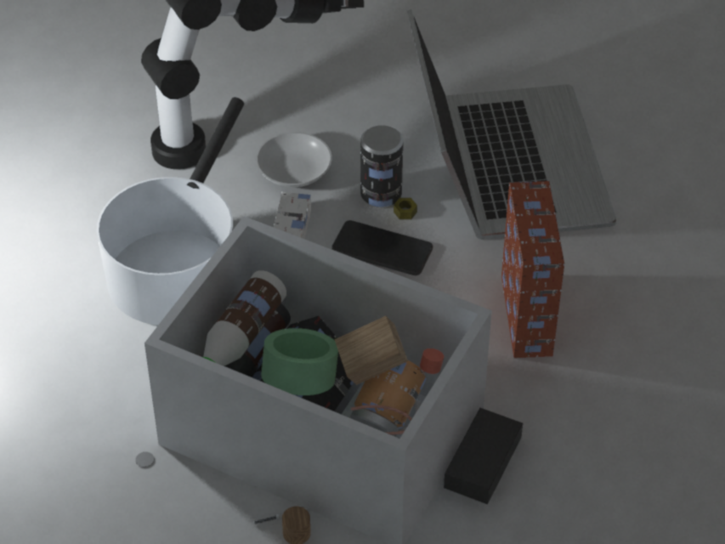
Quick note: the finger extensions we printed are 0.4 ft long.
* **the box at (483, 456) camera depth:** 7.9 ft
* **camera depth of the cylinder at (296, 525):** 7.6 ft
